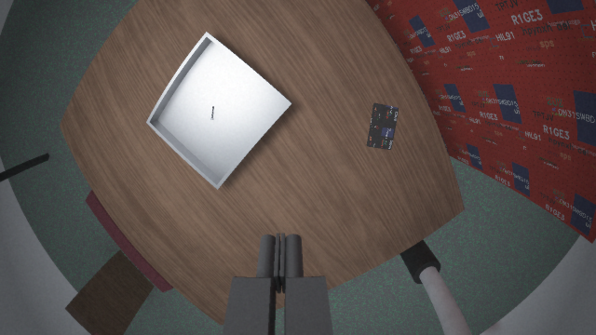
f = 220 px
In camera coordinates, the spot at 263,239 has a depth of 13.5 cm.
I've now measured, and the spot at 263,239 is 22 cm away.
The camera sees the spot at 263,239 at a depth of 22 cm.
